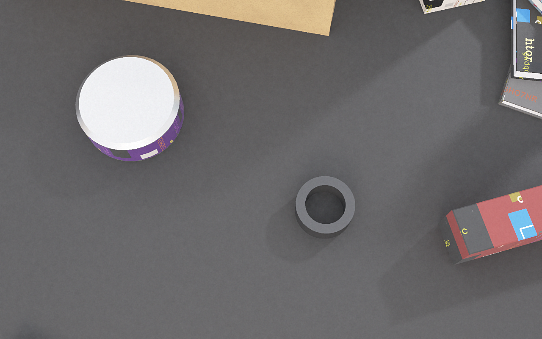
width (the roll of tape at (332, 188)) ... 4.6 centimetres
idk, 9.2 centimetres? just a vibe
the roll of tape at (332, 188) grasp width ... 4.6 centimetres
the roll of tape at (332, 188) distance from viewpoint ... 50.4 centimetres
